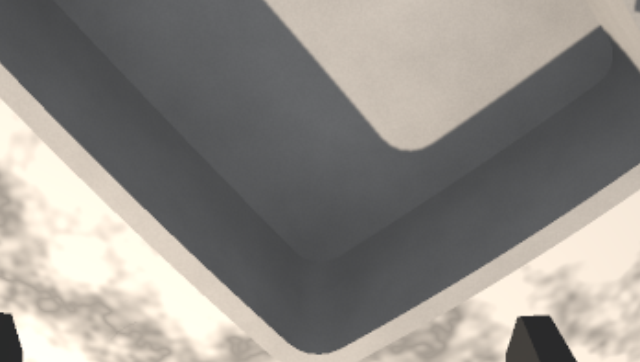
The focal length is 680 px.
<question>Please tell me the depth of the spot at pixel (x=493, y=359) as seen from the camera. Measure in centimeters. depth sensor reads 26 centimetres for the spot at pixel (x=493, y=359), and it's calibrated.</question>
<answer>26 centimetres.</answer>
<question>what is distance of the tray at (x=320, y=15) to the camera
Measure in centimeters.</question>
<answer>About 18.9 centimetres.</answer>
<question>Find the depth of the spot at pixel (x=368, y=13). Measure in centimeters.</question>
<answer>About 18.9 centimetres.</answer>
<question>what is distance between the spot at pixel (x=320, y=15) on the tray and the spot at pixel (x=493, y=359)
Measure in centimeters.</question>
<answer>About 15.3 centimetres.</answer>
